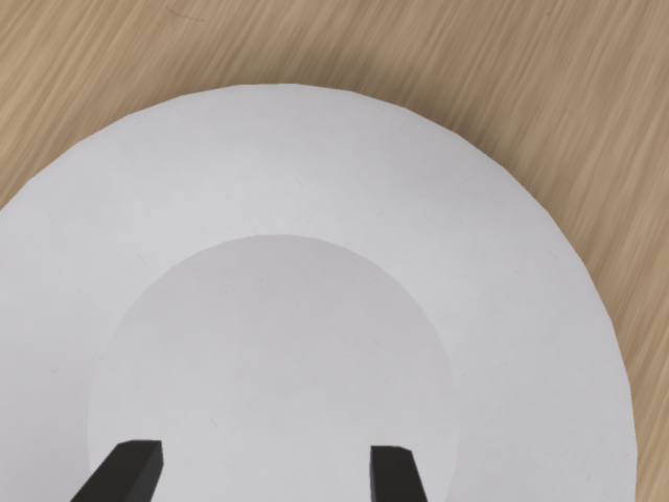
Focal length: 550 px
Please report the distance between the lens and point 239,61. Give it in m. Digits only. 0.184
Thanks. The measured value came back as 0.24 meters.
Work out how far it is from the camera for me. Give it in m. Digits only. 0.24
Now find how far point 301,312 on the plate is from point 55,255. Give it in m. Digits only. 0.094
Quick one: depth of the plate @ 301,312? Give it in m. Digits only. 0.213
